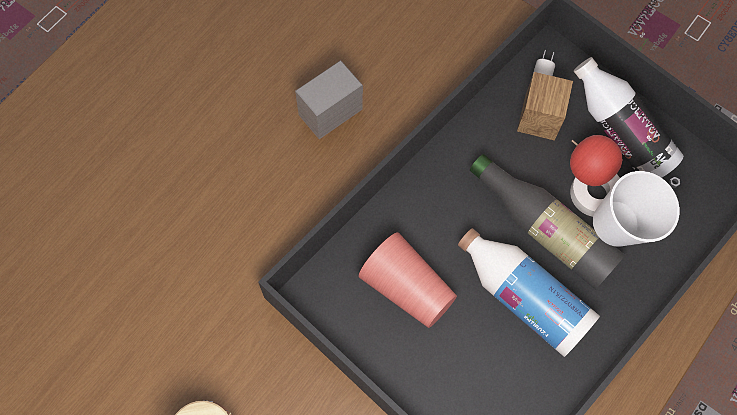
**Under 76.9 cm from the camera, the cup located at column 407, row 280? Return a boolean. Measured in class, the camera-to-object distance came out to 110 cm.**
false

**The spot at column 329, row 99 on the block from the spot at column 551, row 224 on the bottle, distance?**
Straight line: 34.2 cm.

